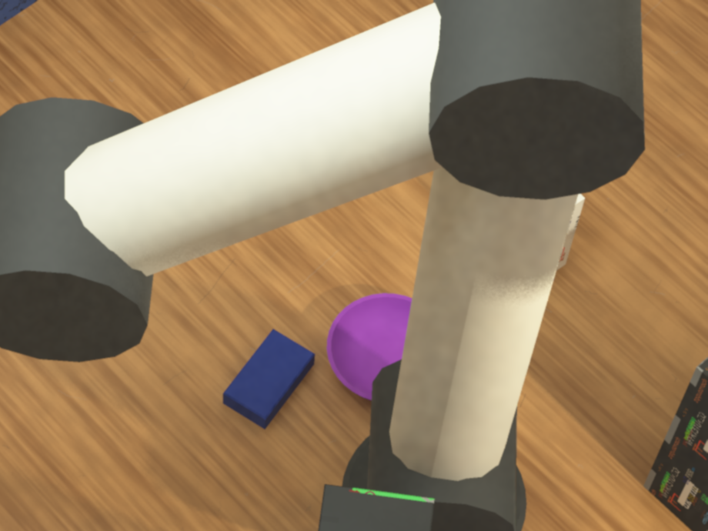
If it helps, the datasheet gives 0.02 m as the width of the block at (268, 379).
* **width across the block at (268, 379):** 0.02 m
